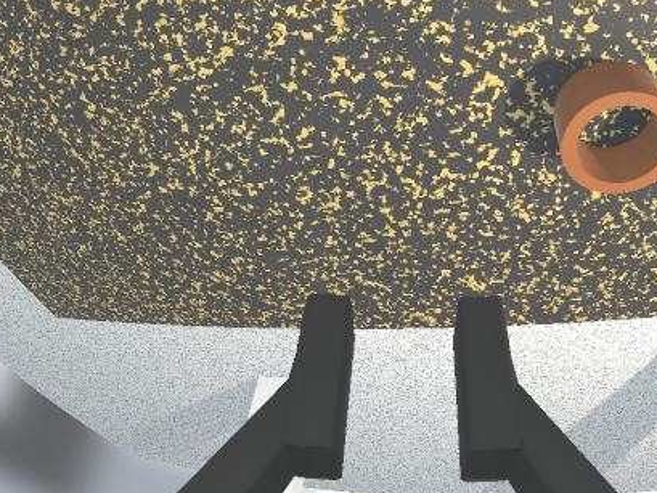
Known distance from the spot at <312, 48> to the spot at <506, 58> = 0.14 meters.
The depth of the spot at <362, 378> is 2.171 meters.
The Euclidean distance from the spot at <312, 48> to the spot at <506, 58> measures 0.14 meters.
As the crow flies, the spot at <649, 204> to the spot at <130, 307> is 0.691 meters.
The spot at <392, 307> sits 0.574 meters from the camera.
